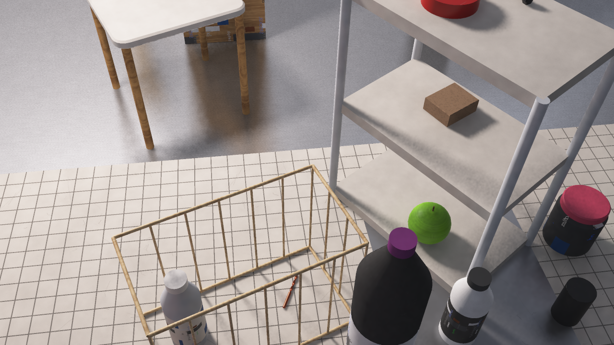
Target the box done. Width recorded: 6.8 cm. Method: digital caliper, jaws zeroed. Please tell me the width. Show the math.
Actual size = 6.8 cm (your figure)
So the width is 6.8 cm.
